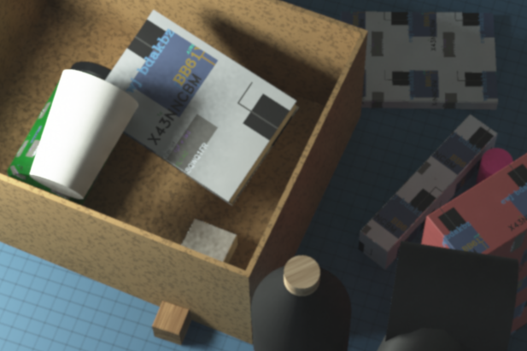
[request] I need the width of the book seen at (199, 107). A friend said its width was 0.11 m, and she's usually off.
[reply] About 0.12 m.
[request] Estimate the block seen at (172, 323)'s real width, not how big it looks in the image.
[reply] I'd put it at 0.03 m.
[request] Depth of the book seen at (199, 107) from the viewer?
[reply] About 1.51 m.
